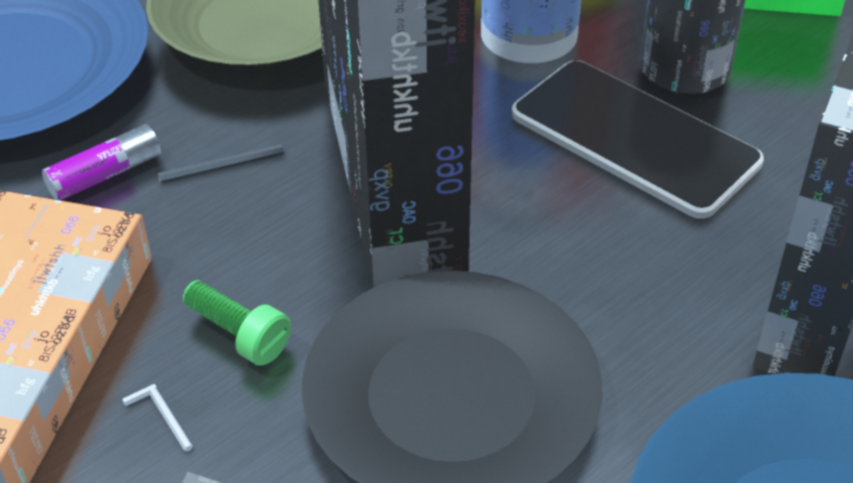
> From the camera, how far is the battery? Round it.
0.78 metres.
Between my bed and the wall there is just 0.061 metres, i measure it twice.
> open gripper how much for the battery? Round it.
0.02 metres.
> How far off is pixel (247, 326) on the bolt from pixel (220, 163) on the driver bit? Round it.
0.16 metres.
